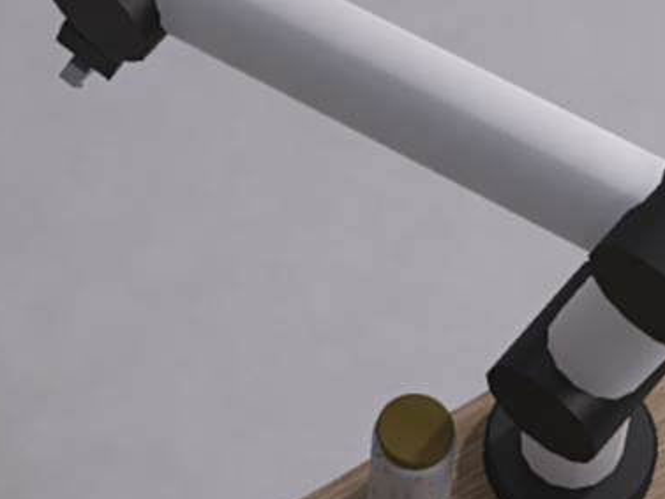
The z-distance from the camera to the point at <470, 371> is 4.38 m.
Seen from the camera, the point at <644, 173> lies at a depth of 3.03 m.
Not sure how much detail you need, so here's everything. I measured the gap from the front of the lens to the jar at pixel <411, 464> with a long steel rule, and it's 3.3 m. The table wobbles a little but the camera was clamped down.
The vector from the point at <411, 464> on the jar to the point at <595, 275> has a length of 0.35 m.
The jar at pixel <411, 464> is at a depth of 3.3 m.
